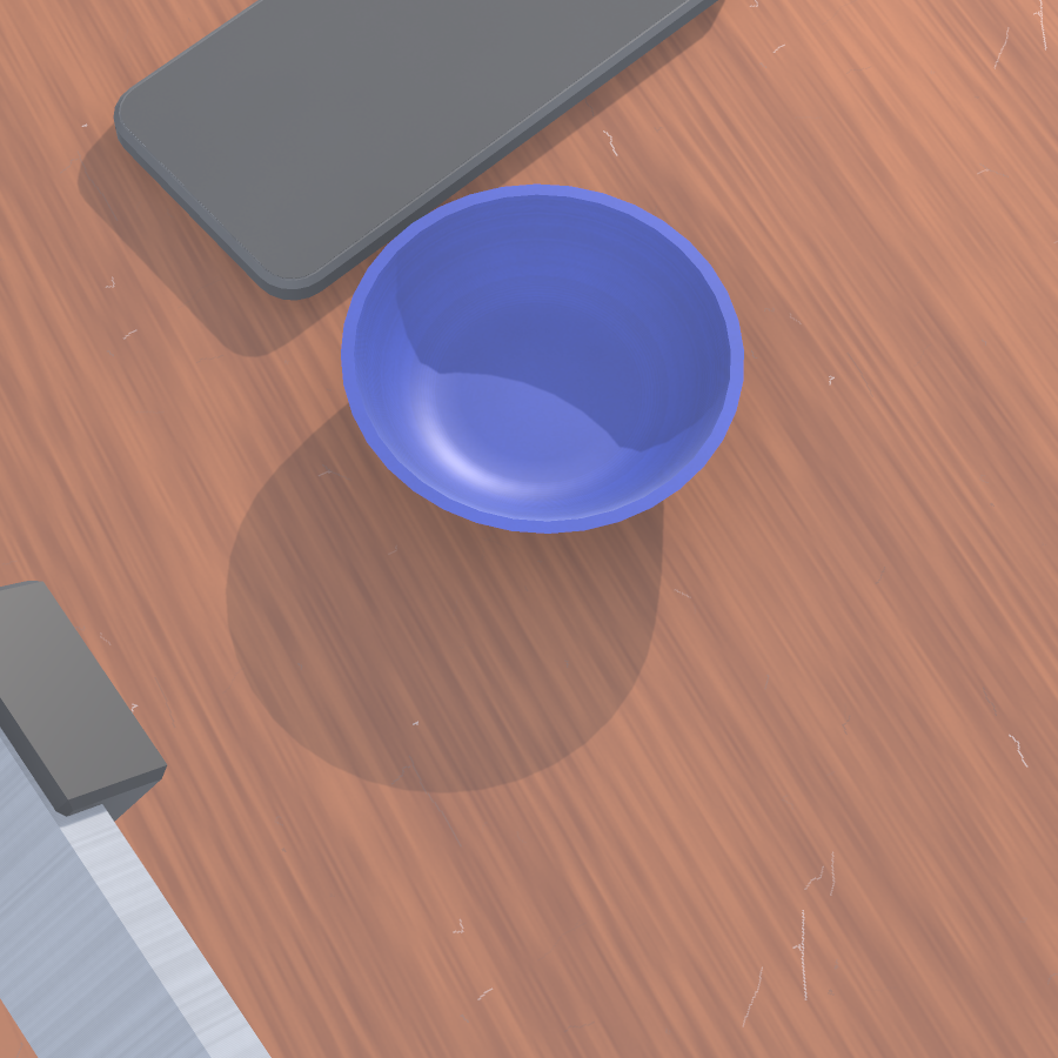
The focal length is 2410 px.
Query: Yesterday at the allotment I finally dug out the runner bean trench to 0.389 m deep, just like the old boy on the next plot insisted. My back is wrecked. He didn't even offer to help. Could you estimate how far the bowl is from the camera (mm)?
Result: 565 millimetres
